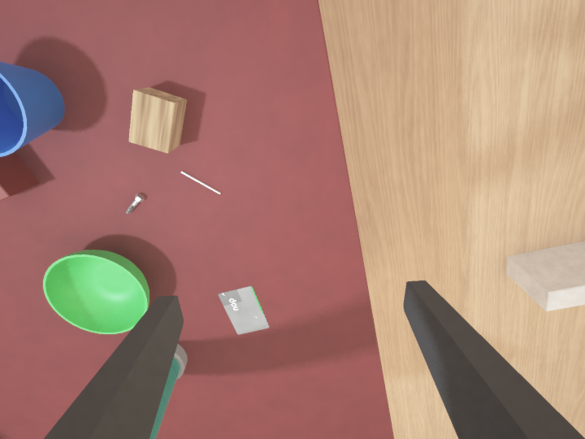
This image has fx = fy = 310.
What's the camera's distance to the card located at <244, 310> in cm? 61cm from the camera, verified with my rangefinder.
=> 61 centimeters.
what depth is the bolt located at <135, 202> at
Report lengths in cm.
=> 50.1 centimeters.
